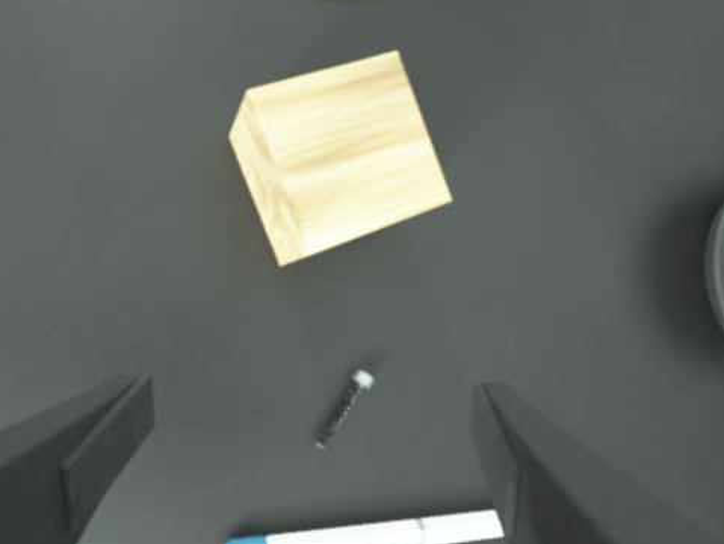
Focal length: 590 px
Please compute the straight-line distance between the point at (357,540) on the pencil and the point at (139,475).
7.3 centimeters
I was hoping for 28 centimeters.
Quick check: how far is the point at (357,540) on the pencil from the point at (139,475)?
7.3 centimeters
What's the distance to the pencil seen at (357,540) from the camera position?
19.6 centimeters
